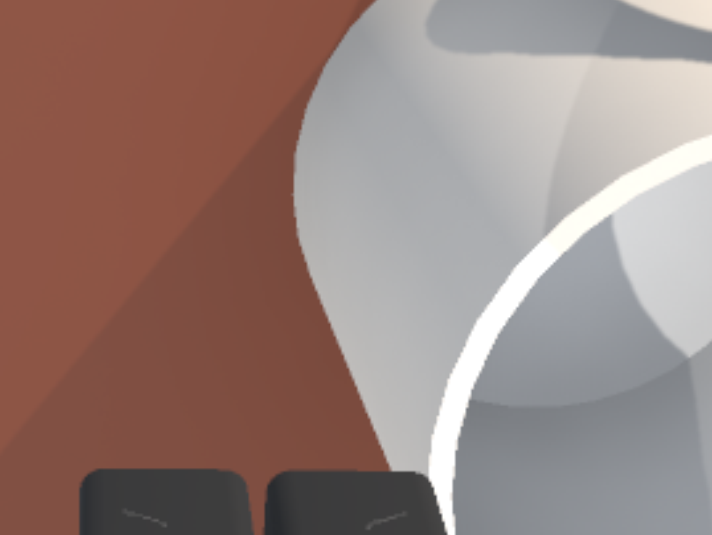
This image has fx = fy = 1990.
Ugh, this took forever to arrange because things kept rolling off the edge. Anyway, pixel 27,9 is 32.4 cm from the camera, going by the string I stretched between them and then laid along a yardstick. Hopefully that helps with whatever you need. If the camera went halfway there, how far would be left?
That comes to 16.2 cm.
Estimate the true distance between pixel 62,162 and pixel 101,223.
Straight line: 1.3 cm.
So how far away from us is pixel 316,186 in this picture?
32.1 cm from the camera.
